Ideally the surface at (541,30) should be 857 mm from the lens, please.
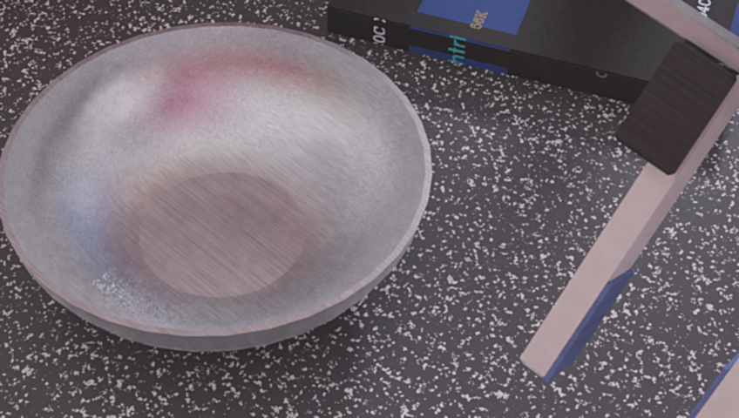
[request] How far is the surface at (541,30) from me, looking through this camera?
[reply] roughly 765 mm
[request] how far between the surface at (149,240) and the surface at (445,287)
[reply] roughly 142 mm
